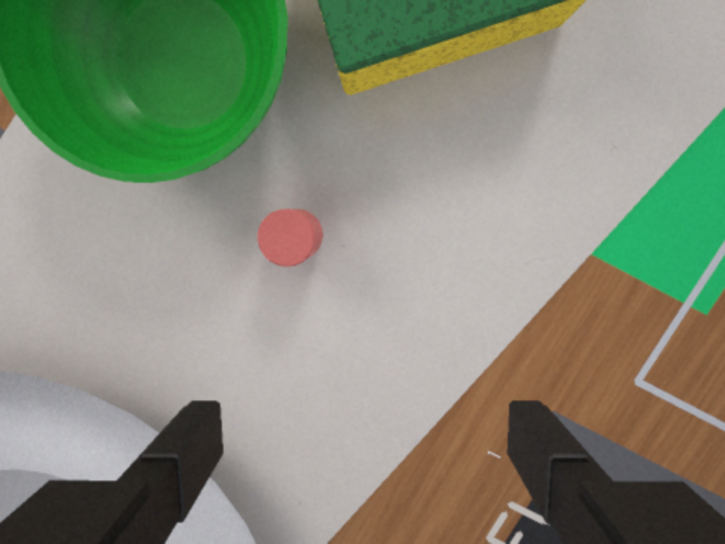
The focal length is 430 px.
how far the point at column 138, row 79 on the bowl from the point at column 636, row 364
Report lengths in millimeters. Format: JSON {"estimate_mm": 250}
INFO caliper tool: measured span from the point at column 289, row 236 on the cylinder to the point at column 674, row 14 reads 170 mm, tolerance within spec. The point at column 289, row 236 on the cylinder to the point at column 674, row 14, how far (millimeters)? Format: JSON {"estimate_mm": 170}
